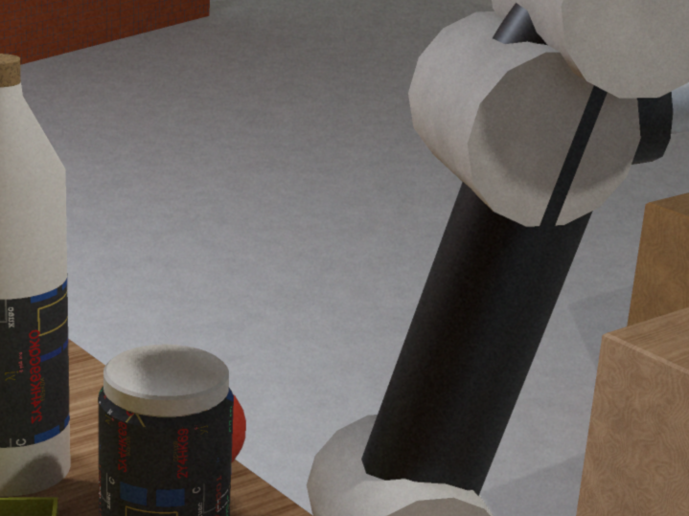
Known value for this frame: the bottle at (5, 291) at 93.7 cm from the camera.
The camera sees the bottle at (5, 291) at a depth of 93.7 cm.
